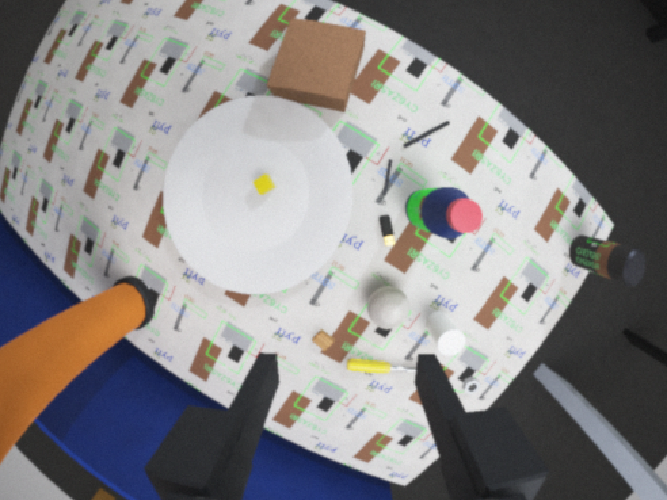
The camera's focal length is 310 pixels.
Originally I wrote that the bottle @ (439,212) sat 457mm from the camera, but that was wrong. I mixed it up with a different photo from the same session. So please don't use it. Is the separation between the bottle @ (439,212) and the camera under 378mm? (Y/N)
Y.
